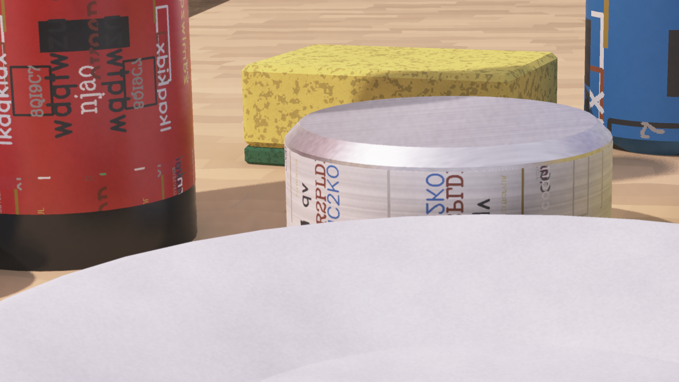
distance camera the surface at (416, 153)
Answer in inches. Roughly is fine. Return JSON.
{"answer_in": 14}
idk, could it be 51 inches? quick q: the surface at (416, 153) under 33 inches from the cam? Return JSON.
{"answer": true}
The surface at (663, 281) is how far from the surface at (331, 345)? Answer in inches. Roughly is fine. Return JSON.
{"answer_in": 3}
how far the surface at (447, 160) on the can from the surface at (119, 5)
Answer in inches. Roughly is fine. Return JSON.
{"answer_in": 4}
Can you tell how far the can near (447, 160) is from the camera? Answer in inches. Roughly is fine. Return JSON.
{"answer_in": 14}
